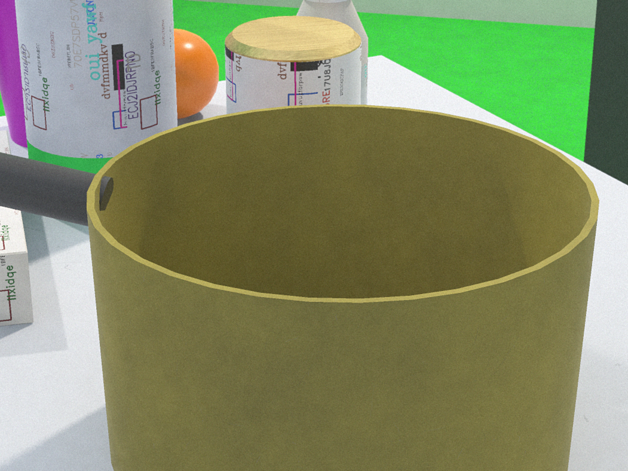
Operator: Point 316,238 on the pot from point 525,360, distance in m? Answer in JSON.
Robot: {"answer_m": 0.187}
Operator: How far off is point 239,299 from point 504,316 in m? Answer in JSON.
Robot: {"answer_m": 0.092}
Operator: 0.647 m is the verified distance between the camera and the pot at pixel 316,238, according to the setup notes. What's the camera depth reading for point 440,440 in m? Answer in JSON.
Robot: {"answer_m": 0.484}
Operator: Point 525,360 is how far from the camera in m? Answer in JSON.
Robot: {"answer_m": 0.491}
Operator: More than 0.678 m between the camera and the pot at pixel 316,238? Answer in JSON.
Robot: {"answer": false}
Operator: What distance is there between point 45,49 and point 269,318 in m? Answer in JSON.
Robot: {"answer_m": 0.332}
